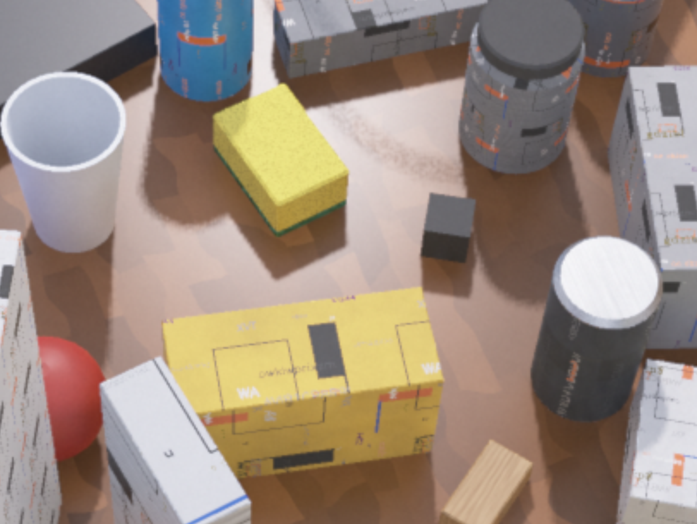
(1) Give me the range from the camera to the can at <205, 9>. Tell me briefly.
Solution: Close to 1.365 meters.
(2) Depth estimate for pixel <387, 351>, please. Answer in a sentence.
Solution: It's 1.241 meters away.
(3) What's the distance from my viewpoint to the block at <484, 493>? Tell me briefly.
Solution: Estimated at 1.268 meters.
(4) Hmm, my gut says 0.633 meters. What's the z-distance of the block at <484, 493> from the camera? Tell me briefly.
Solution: Approximately 1.268 meters.
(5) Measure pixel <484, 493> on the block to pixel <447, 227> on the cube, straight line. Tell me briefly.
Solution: Just about 0.192 meters.
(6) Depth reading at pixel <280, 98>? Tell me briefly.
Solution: Around 1.406 meters.
